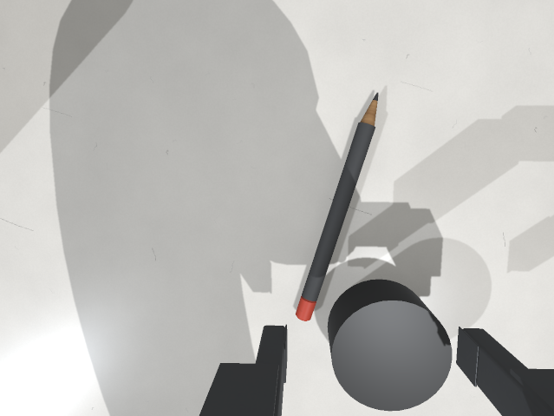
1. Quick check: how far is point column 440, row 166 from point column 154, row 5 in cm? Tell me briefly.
Around 16 centimeters.
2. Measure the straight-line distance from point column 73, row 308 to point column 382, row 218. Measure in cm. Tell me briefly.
Roughly 17.6 centimeters.
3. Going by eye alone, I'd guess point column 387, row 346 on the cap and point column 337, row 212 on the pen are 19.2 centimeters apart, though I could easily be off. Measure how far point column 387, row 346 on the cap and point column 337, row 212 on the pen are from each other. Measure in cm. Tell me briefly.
About 6.4 centimeters.
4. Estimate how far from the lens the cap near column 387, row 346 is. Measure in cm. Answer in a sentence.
Its depth is about 14.3 centimeters.
